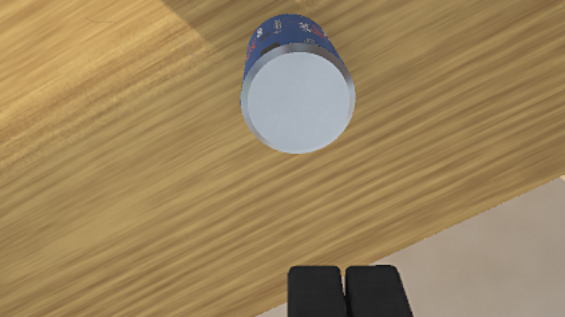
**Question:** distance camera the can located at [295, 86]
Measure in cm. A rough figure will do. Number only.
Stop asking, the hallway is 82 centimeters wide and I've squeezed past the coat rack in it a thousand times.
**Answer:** 29

